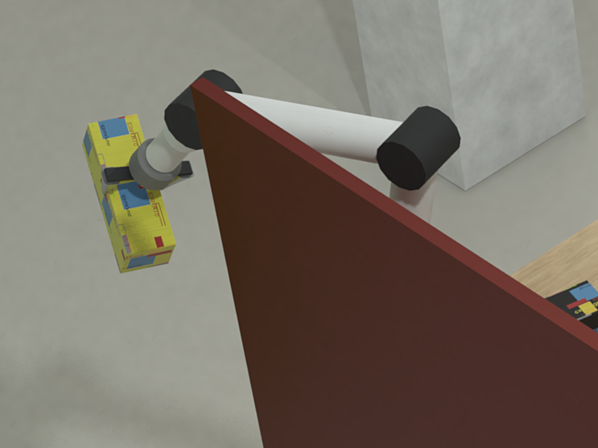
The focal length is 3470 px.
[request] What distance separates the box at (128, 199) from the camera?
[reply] 4.65 meters
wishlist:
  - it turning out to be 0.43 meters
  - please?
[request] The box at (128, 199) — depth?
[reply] 4.65 meters
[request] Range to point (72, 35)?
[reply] 6.75 meters
